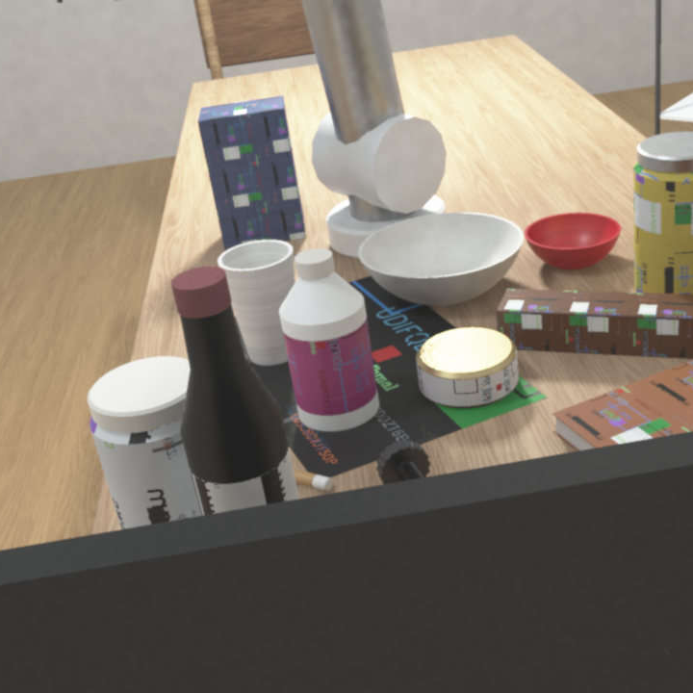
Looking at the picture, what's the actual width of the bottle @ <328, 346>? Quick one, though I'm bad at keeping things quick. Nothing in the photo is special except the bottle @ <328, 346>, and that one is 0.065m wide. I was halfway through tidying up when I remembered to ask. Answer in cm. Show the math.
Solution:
Real size = 6.5 cm (from the question)
Answer: 6.5 cm
